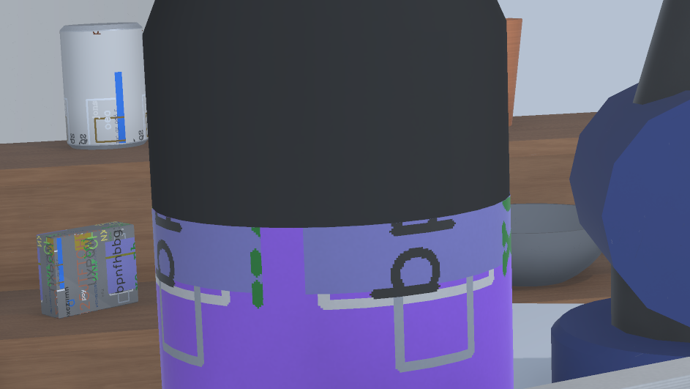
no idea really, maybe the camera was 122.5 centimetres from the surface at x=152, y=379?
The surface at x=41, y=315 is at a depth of 128.8 centimetres.
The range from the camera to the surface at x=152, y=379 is 143.1 centimetres.
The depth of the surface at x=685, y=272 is 60.7 centimetres.
